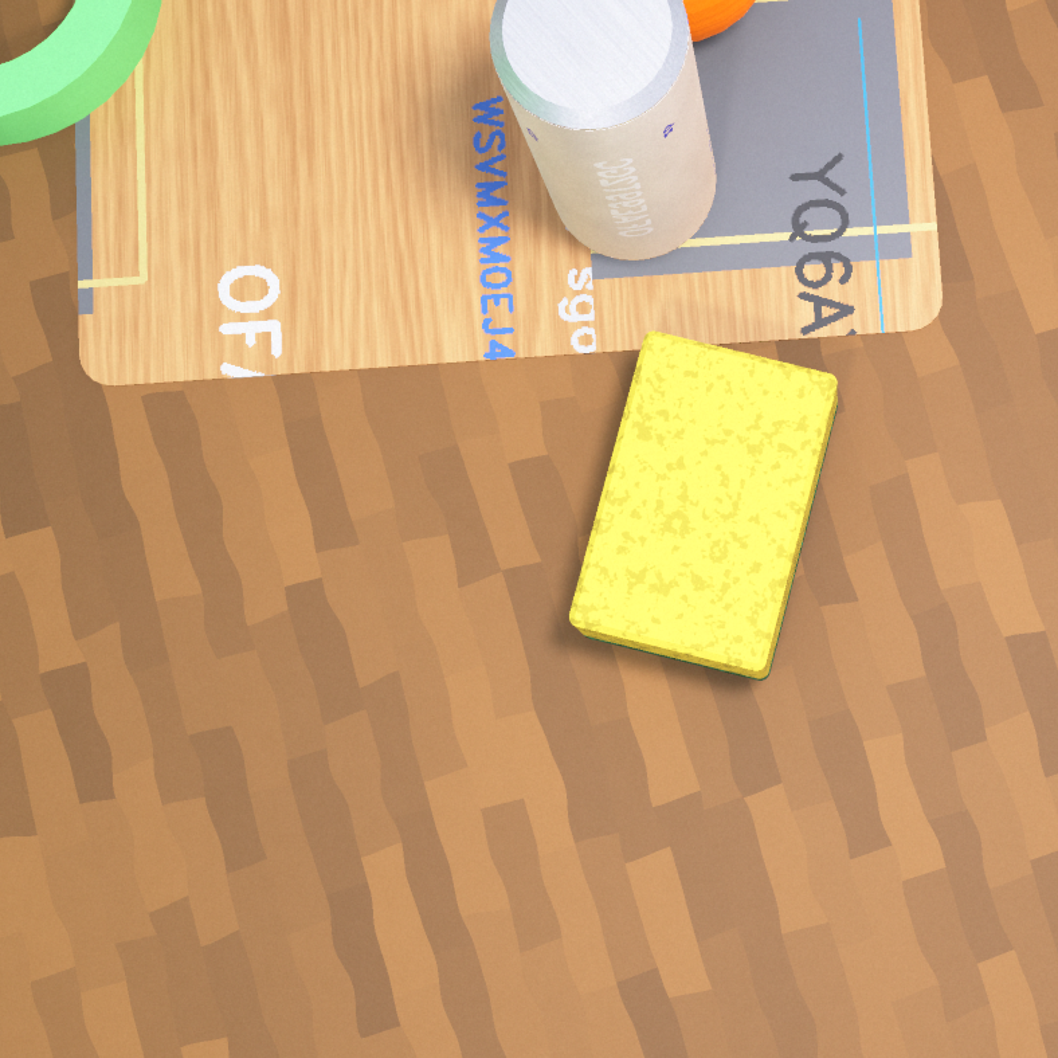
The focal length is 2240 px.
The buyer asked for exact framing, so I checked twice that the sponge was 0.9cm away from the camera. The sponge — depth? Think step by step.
0.9cm can't be right, so I'll go by the picture.
Physical span ≈ 6.1 cm
Opposite edges: (606, 479), (804, 530)
Span in pixels = √((804 − 606)² + (530 − 479)²) = 204 px
Distance = focal length × physical span ÷ span in pixels = 2240 × 6.1 ÷ 204 = 67.0 cm
